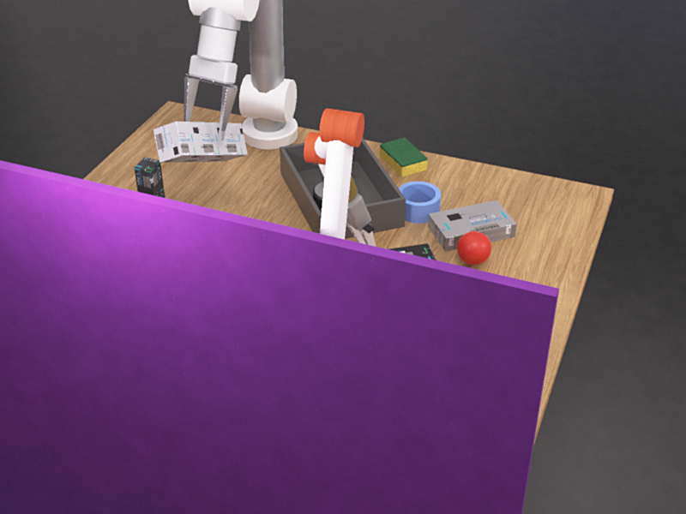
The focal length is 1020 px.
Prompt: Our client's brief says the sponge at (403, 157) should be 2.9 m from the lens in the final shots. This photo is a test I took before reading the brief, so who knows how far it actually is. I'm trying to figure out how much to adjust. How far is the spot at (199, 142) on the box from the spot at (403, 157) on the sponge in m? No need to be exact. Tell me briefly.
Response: approx 0.6 m

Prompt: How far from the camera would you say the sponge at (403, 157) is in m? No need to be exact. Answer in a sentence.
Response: I'd estimate 2.4 m.

